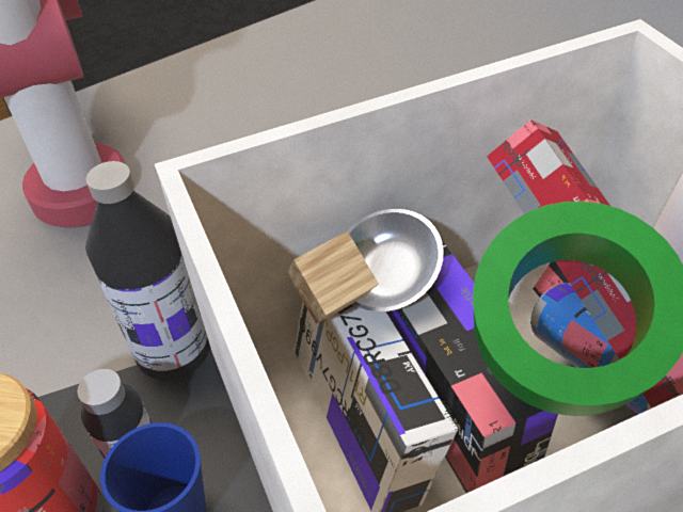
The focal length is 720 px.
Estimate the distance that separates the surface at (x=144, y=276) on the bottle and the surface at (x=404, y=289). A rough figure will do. approximately 19 cm
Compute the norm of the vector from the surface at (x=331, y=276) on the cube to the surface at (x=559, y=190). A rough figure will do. approximately 16 cm
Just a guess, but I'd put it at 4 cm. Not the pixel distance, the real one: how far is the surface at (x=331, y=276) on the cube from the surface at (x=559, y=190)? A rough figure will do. approximately 16 cm
